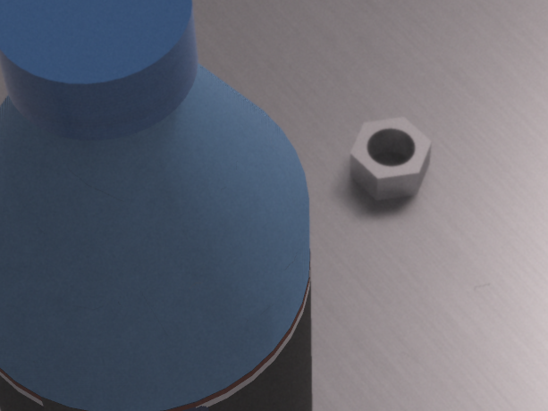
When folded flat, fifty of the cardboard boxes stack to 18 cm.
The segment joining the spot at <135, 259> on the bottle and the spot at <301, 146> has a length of 18.4 cm.
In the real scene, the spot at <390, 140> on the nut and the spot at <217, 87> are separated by 16.9 cm, point to point.
